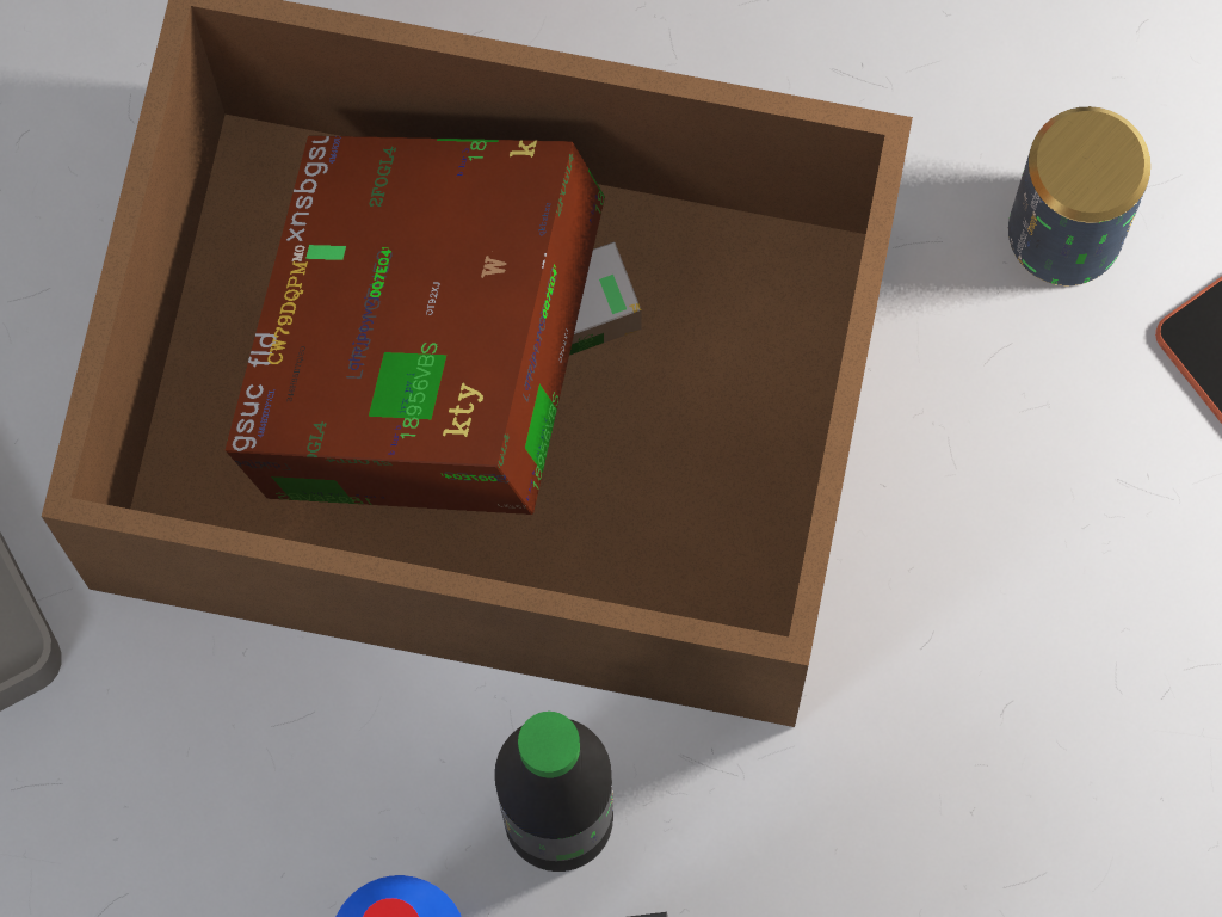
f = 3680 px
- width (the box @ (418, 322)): 0.17 m
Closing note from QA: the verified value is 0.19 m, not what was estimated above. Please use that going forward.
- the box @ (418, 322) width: 0.19 m
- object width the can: 0.07 m
